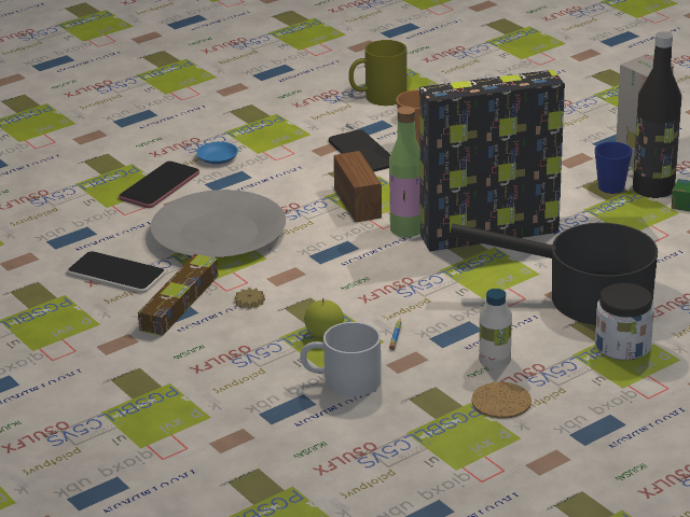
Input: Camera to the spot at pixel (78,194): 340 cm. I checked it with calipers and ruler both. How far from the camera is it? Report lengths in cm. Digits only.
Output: 340
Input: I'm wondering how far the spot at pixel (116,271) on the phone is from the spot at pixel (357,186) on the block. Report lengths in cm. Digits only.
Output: 44
